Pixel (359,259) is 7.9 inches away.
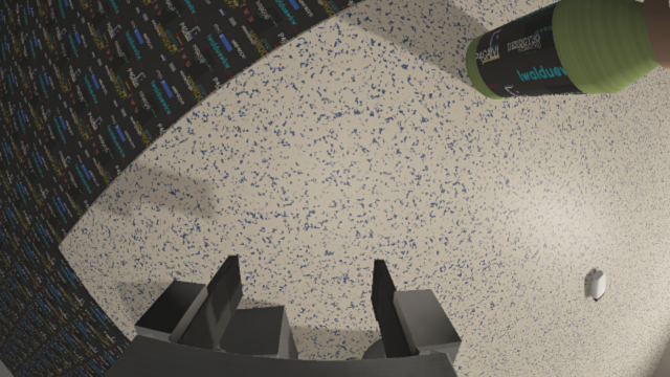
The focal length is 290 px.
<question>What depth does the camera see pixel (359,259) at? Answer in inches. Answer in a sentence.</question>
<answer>The scene depth at pixel (359,259) is 7.9 inches.</answer>
